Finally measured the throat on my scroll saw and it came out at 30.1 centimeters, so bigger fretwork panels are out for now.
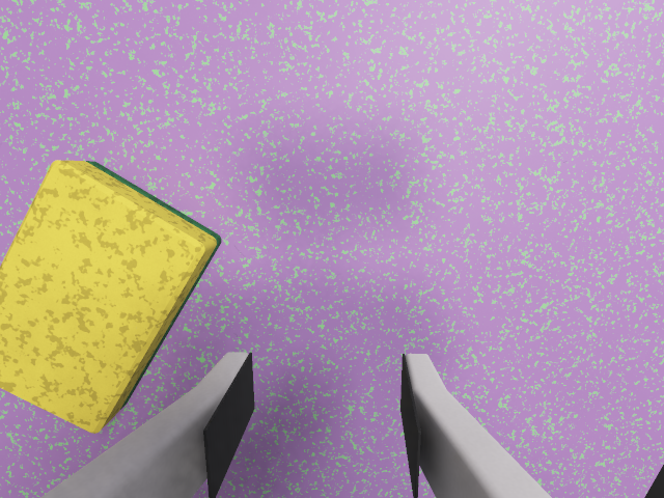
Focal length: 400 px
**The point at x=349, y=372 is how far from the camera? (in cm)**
21

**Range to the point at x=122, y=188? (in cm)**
18.4

